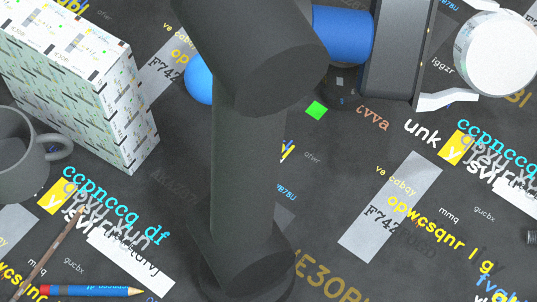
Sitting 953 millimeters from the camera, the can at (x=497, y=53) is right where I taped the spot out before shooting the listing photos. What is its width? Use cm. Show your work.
Distance from the camera ≈ 95.3 cm (from the question)
Edge pixels: (466, 21), (528, 83)
Size in the image = √((528 - 466)² + (83 - 21)²) = 88 px
Focal length ≈ 1080 px
Physical size = distance from the camera · size in the image / focal length = 95.3 · 88 / 1080 = 7.8 cm
